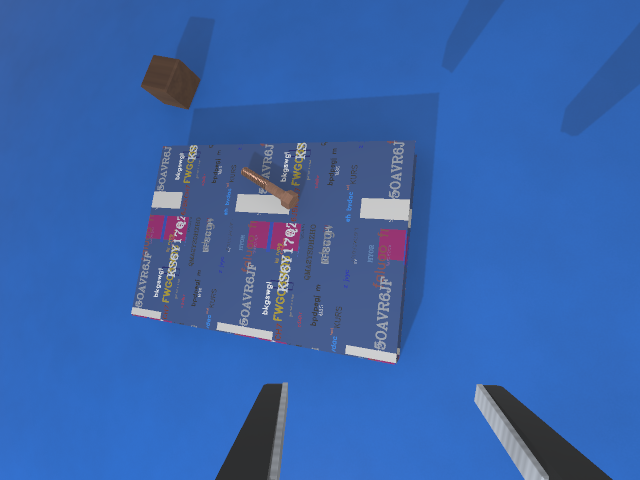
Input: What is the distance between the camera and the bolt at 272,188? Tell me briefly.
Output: 20.1 centimeters.
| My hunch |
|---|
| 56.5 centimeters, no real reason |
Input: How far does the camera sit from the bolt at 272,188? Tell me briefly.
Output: Close to 20.1 centimeters.
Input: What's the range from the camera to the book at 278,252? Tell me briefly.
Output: Looks like 20.2 centimeters.
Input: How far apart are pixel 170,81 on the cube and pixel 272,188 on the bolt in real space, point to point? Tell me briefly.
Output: Looks like 12.5 centimeters.
